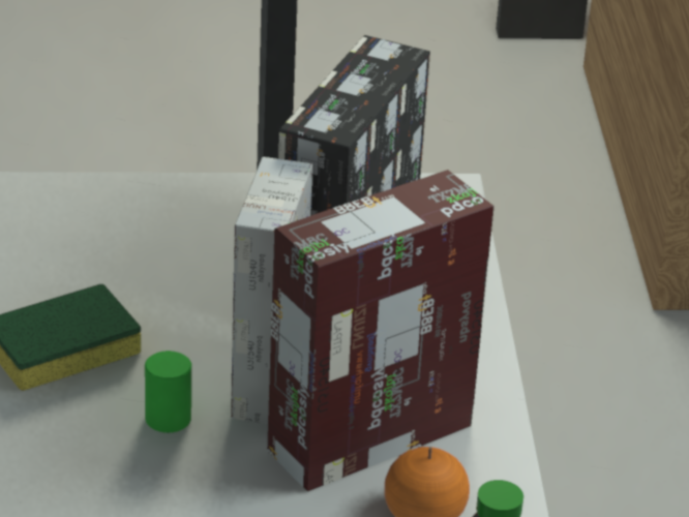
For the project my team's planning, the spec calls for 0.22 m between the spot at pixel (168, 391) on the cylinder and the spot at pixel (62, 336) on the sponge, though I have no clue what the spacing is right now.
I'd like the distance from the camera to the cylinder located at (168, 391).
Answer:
1.74 m.
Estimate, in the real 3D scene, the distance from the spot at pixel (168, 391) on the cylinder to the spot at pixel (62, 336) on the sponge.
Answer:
0.12 m.
